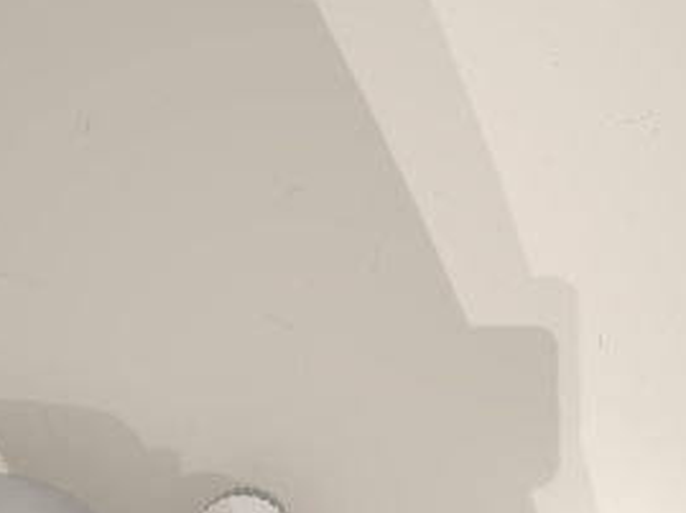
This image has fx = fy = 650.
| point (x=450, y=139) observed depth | 214mm. |
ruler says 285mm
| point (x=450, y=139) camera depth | 285mm. |
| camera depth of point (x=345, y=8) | 293mm. |
